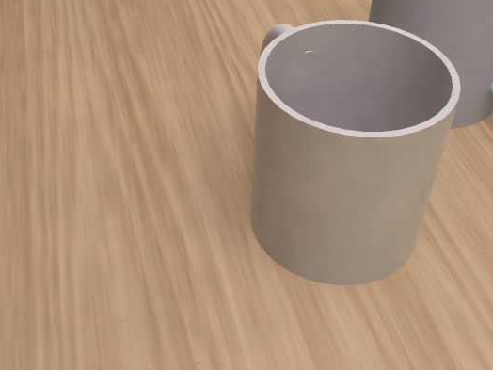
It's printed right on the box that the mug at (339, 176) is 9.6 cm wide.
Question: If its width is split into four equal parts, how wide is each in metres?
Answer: 0.024m

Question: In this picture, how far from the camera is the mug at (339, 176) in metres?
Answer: 0.338m

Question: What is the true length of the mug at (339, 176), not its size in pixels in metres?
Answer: 0.15m

